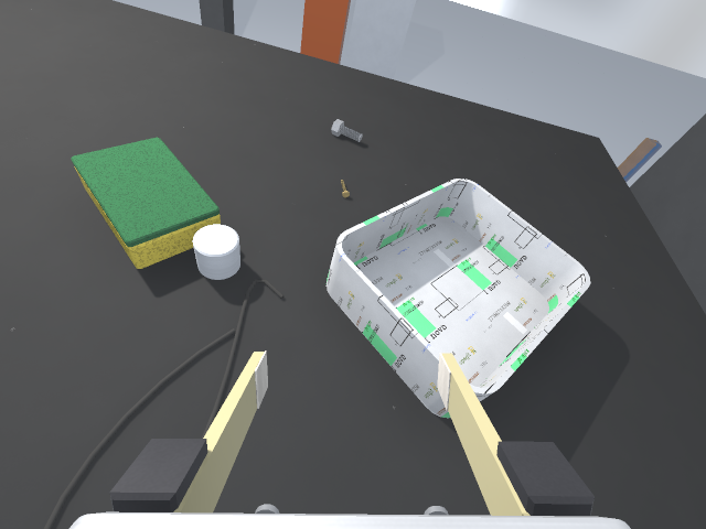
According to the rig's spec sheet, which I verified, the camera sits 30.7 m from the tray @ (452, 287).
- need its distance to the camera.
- Roughly 30.7 cm. The 30.7 m figure must have the wrong number or unit.
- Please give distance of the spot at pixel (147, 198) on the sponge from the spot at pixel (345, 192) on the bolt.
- 17.1 cm
